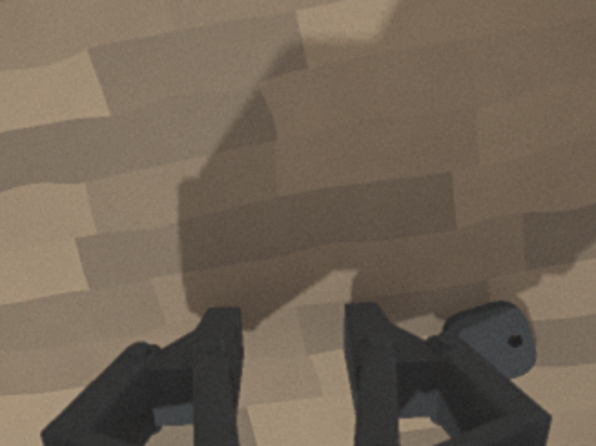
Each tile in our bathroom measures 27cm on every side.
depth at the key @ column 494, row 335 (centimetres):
13
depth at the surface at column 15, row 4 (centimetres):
11
